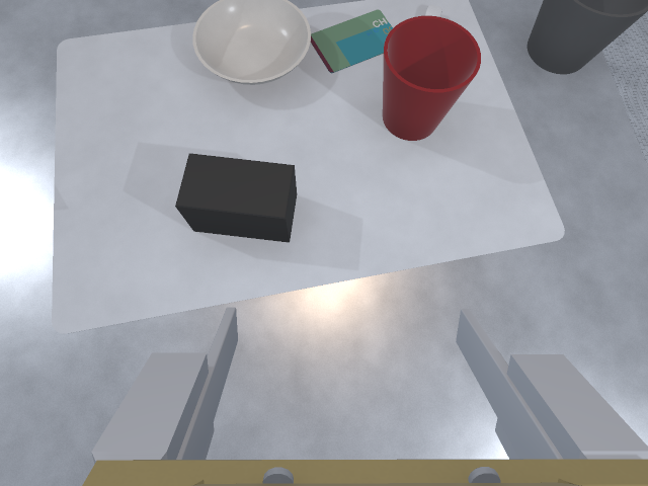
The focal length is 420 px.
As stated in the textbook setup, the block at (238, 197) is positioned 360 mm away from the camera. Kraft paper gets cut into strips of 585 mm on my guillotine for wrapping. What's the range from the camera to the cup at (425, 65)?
435 mm

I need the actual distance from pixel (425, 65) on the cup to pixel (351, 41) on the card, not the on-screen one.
112 mm

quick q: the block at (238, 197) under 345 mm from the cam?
no

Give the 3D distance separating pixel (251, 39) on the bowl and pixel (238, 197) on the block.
240 mm

